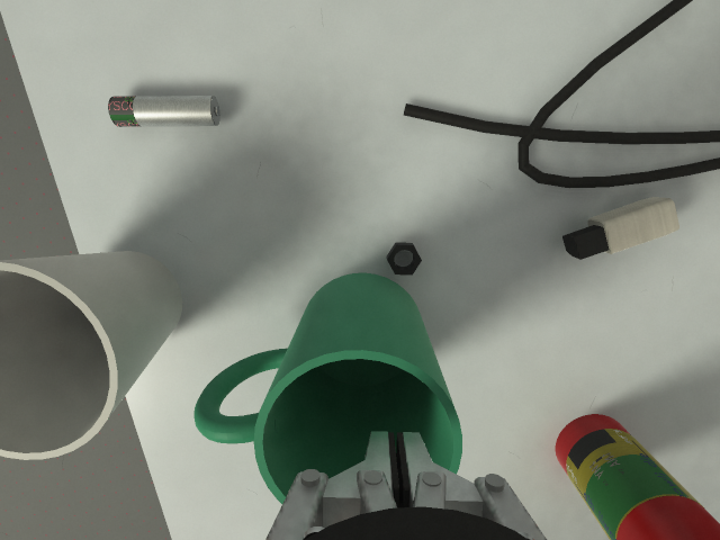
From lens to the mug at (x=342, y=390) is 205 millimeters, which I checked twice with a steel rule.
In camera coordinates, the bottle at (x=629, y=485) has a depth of 173 millimeters.
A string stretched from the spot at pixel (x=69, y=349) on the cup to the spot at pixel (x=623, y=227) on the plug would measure 245 millimeters.
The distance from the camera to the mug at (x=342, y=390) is 205 millimeters.
